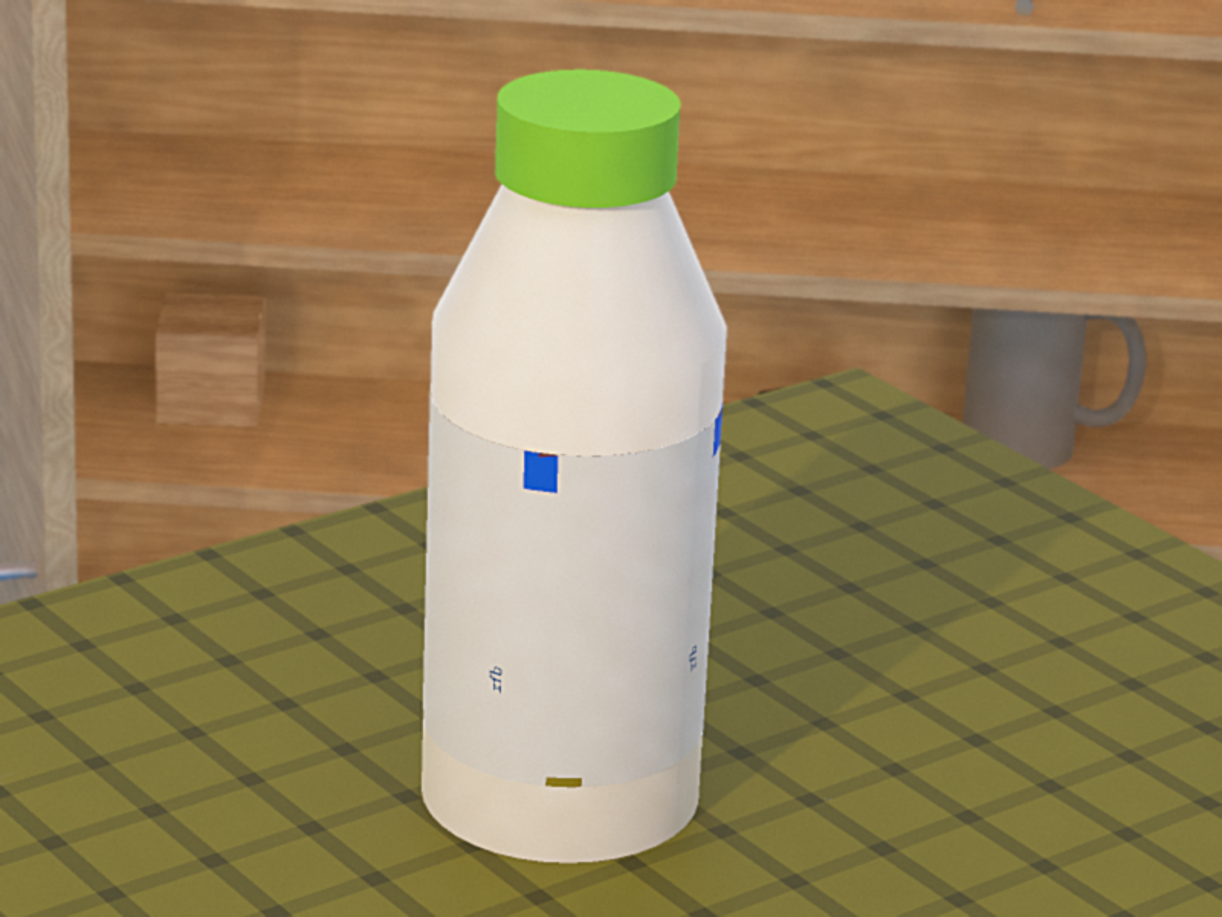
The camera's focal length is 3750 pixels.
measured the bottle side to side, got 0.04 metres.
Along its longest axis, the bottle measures 0.11 metres.
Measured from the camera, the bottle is 0.51 metres away.
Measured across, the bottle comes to 0.04 metres.
